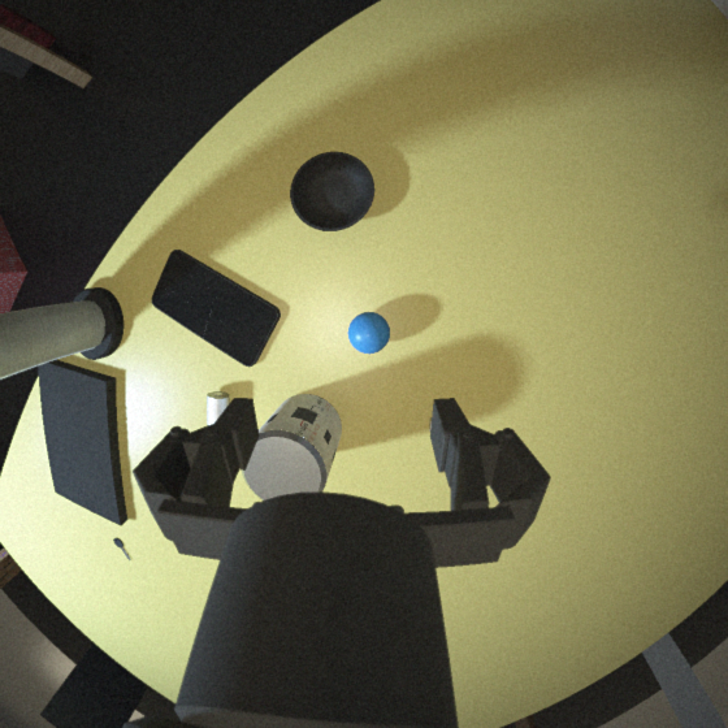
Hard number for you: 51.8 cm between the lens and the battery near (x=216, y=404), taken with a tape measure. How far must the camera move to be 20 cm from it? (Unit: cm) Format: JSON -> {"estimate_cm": 31.8}
